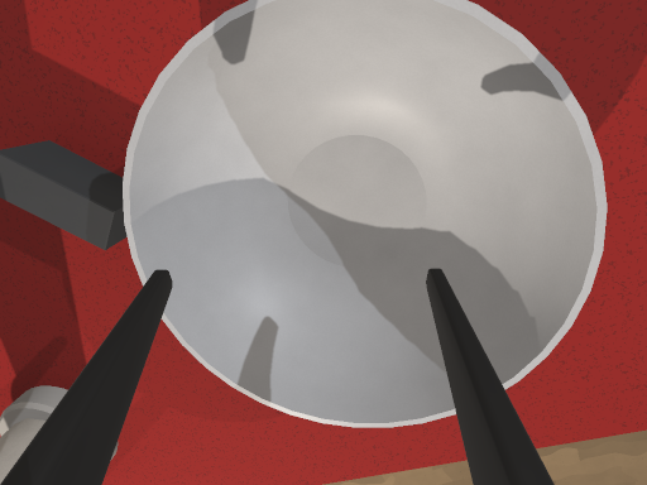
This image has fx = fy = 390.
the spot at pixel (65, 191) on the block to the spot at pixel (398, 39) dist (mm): 172
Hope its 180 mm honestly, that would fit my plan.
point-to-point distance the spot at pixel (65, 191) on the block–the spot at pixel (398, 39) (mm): 172
